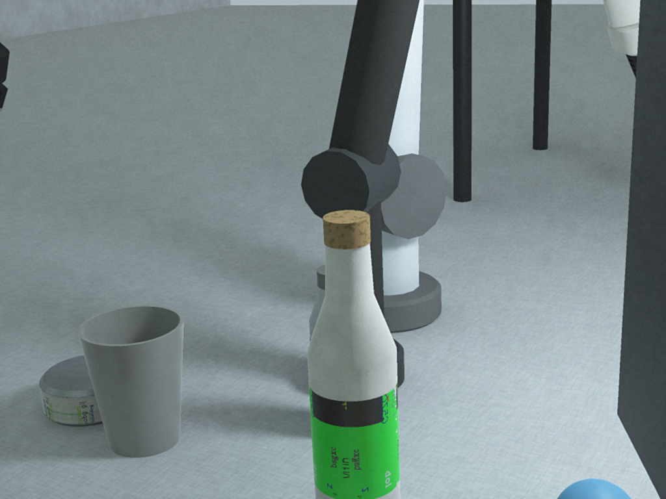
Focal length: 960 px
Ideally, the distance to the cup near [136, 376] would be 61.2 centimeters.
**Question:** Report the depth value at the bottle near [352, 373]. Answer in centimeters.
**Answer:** 61.5 centimeters

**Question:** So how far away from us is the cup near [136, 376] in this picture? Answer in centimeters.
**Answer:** 75.7 centimeters

